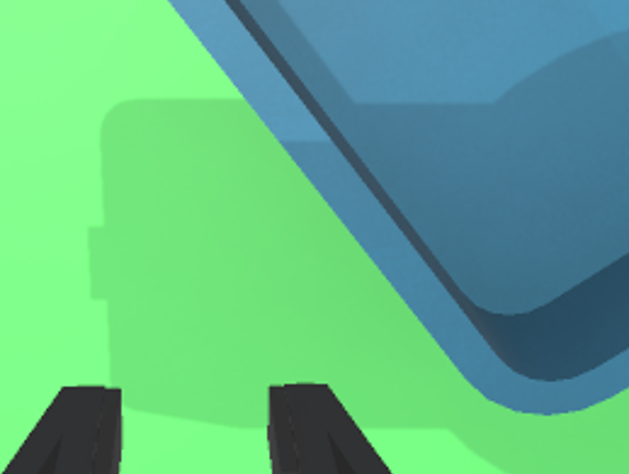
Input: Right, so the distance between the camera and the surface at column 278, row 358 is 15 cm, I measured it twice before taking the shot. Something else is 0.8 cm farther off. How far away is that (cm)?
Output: 15.8 cm
